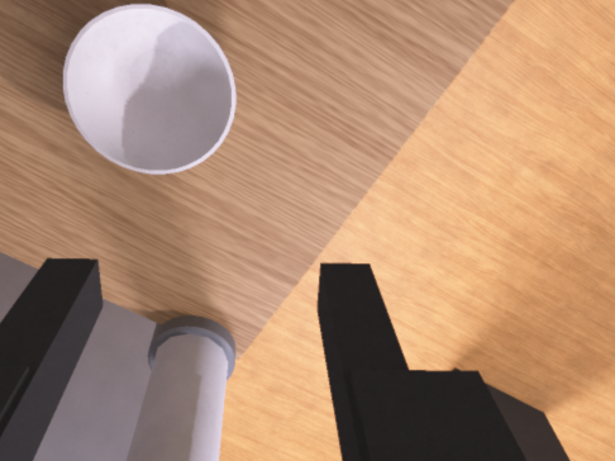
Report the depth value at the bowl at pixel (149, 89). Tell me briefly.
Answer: 43.3 centimetres.
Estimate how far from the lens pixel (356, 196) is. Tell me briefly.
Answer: About 49.7 centimetres from the camera.
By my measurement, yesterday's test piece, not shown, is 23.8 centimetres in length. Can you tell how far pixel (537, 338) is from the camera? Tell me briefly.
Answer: 152.8 centimetres from the camera.
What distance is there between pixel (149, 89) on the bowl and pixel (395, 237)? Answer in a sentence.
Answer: It's about 98.2 centimetres.
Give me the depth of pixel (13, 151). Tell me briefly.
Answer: Maybe 45.7 centimetres.
